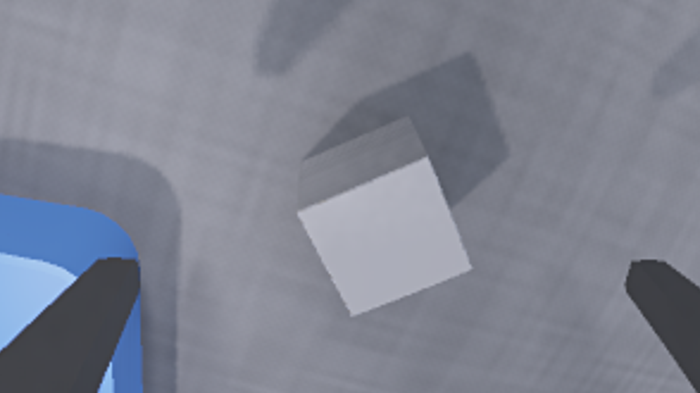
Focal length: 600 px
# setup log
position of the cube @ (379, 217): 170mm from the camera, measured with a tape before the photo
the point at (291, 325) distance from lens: 233mm
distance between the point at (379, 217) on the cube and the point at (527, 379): 132mm
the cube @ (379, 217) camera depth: 170mm
